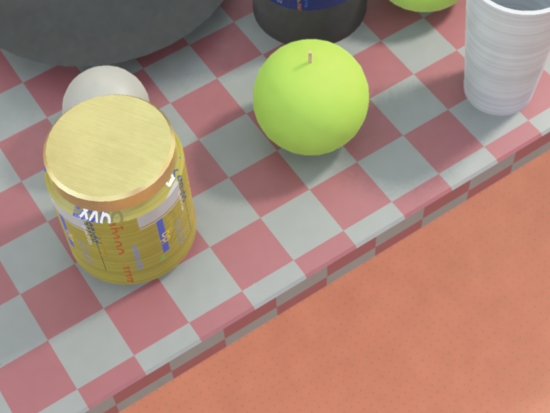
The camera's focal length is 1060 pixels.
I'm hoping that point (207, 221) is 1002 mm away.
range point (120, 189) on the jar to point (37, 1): 280 mm
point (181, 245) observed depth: 678 mm
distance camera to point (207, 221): 714 mm
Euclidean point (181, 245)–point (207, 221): 41 mm
